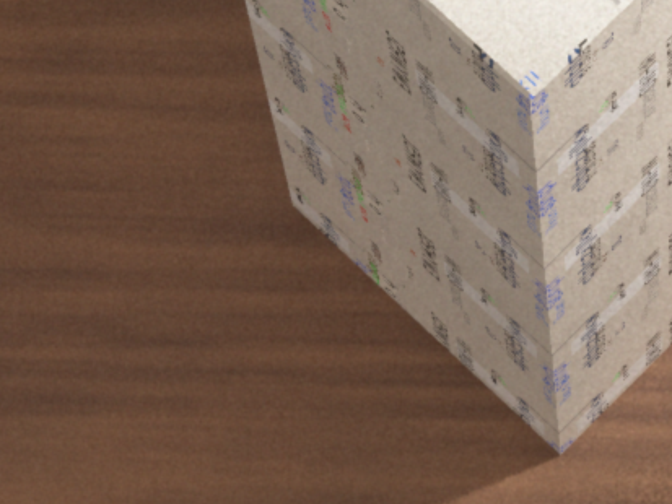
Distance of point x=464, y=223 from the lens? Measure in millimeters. Around 891 mm.
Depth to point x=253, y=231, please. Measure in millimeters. Point x=253, y=231 sits about 1000 mm away.
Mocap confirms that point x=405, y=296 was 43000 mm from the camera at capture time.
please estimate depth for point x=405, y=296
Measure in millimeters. 43000 mm can't be right. It looks like about 982 mm.
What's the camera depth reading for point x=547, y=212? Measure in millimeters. Approximately 844 mm.
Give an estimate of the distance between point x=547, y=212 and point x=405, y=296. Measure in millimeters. I get 140 mm.
